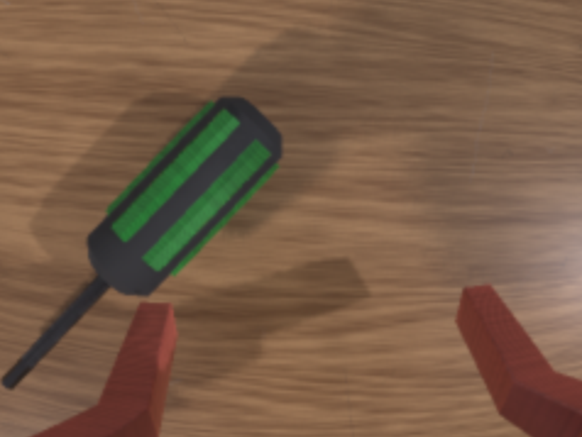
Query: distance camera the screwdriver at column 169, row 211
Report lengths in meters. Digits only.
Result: 0.093
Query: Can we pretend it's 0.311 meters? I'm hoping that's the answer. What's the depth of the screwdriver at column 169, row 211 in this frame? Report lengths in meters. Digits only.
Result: 0.093
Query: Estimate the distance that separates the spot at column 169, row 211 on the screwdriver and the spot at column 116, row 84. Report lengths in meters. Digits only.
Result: 0.04
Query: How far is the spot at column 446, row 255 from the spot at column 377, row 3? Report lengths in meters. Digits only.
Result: 0.066
